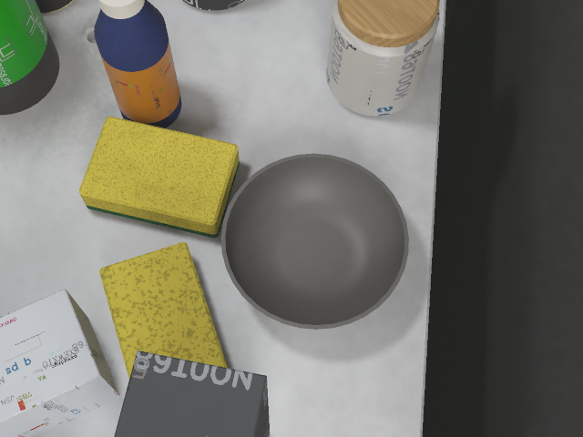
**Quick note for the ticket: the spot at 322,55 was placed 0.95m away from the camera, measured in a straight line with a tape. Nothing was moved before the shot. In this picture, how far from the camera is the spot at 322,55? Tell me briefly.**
The answer is 0.95m.

